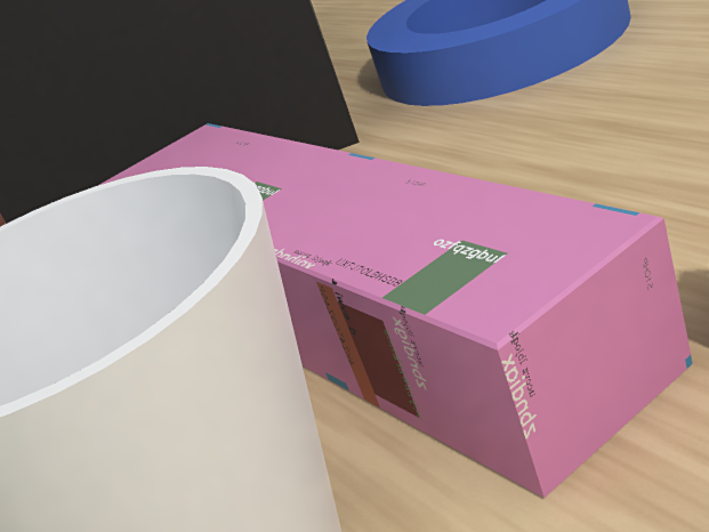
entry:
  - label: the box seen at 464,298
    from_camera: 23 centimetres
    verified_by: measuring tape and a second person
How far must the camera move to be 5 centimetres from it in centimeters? 18 centimetres
